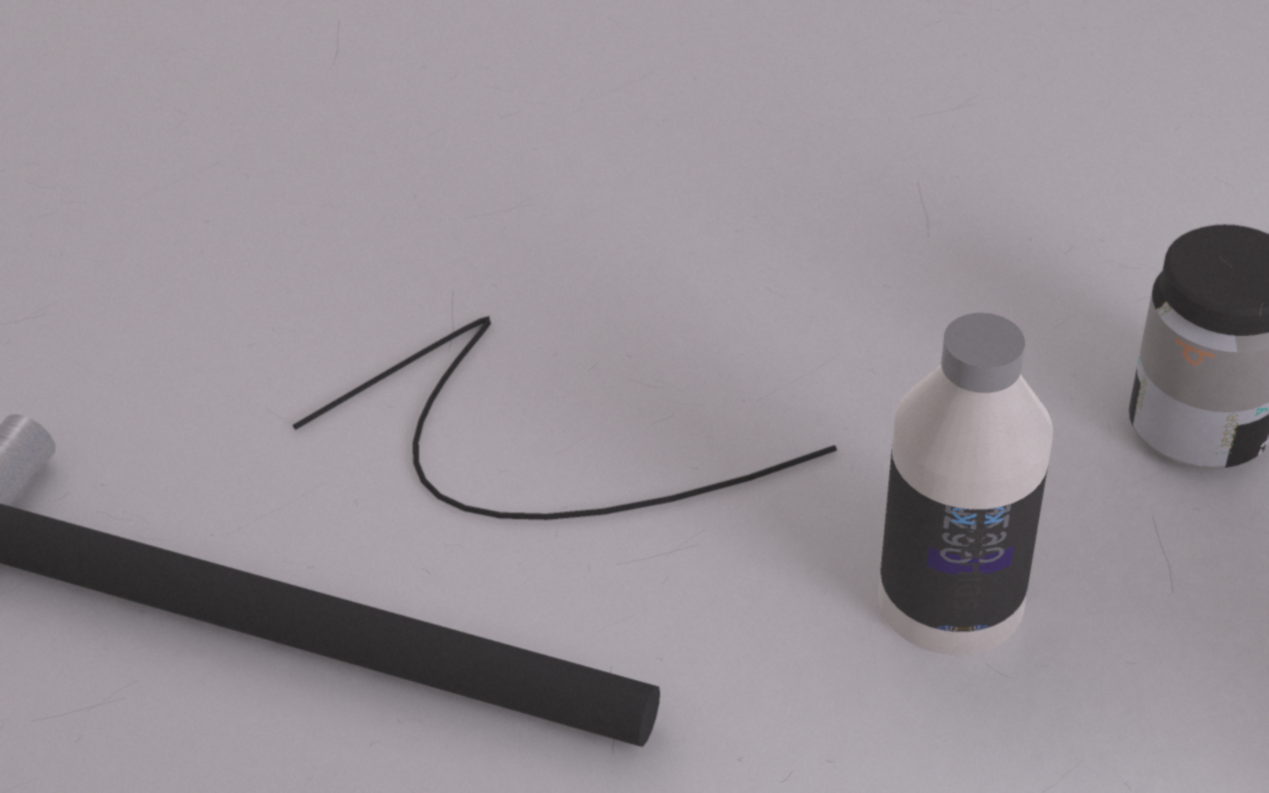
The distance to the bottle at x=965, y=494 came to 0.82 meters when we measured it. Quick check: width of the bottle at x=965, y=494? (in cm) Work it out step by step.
Distance from the camera = 82.0 cm (your figure)
Endpoints: (889, 475), (1043, 491)
Apparent size = sqrt((1043 - 889)^2 + (491 - 475)^2) = 155 px
Focal length ≈ 2120 px
True size = distance from the camera * apparent size / focal length = 82.0 * 155 / 2120 = 6.0 cm
